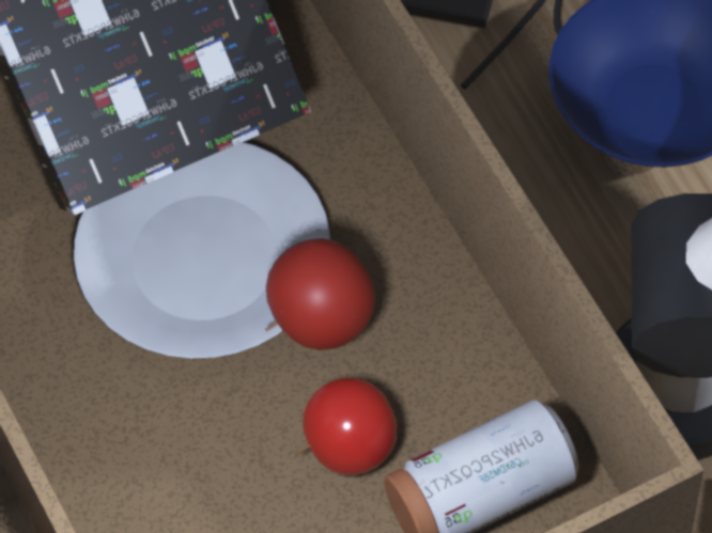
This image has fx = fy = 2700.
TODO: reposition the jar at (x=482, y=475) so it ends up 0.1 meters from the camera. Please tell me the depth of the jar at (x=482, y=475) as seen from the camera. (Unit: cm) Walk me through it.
True size: about 6.6 cm
Opposite edges: (462, 435), (502, 517)
Size in the image = sqrt((502 - 462)^2 + (517 - 435)^2) = 91 px
Depth = focal length * true size / size in the image = 2700 * 6.6 / 91 = 195.8 cm
